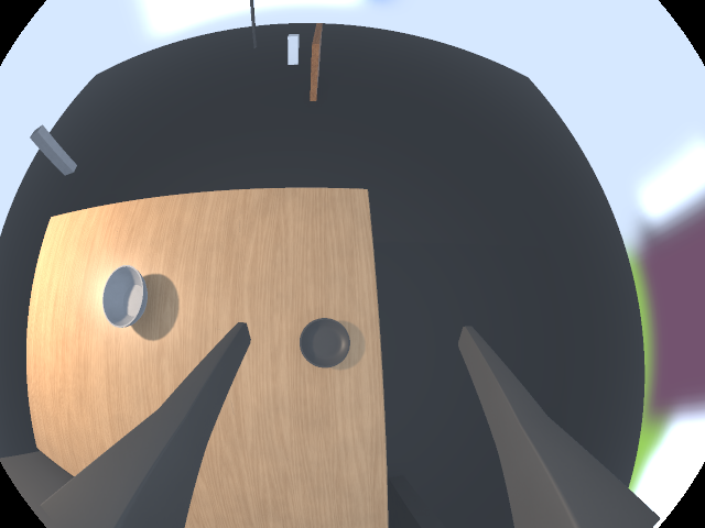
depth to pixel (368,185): 1618 mm
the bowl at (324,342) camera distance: 392 mm
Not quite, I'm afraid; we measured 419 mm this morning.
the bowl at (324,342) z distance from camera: 419 mm
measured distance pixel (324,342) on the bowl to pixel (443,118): 2592 mm
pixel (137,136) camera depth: 1663 mm
